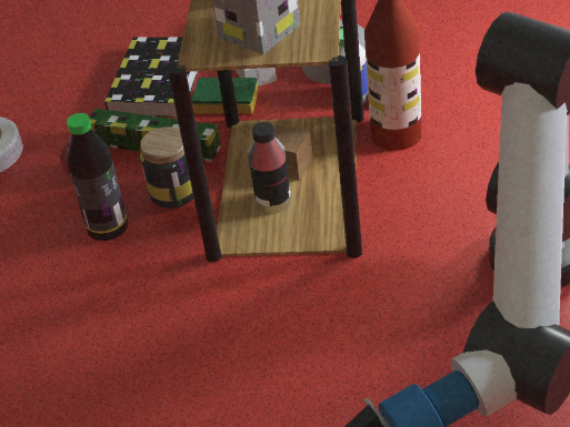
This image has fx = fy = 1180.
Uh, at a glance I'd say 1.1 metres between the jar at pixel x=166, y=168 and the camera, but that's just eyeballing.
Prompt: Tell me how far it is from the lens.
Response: 1.63 metres

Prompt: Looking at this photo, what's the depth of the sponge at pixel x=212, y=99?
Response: 1.83 metres

